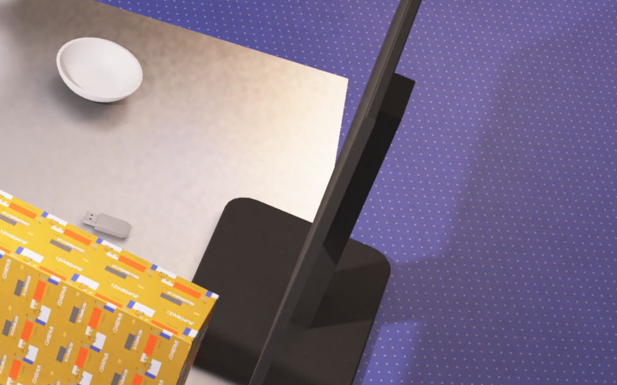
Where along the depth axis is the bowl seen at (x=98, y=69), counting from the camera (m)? 2.19
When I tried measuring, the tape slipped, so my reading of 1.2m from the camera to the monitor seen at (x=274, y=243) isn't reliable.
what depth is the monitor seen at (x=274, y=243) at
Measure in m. 2.08
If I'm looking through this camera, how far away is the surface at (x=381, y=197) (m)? 2.18
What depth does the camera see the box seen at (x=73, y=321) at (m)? 1.8
